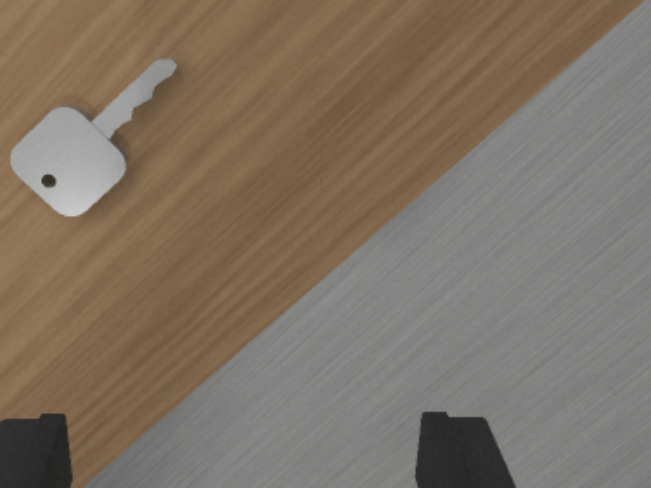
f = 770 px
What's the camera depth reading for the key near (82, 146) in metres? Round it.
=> 0.2 metres from the camera.
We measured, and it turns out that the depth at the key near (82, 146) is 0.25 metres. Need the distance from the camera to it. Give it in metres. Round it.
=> Based on your figure, 0.25 metres.
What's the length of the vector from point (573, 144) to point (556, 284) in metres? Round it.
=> It comes to 0.05 metres.
